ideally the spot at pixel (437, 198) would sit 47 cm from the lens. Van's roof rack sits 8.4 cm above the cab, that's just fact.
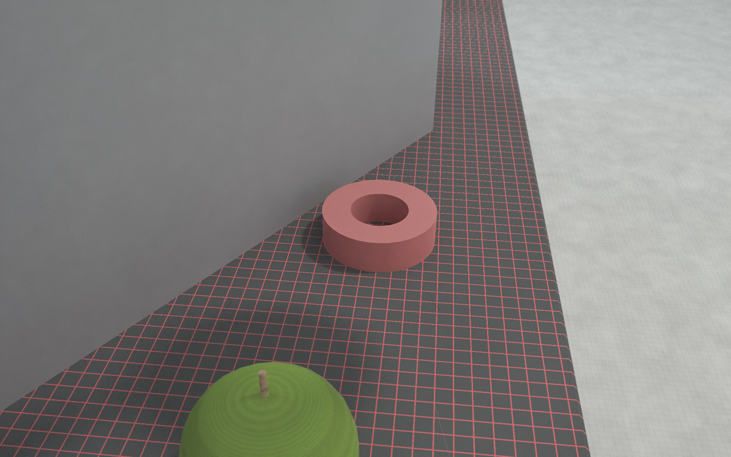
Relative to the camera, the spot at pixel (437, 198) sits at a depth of 42.9 cm.
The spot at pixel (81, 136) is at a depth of 27.4 cm.
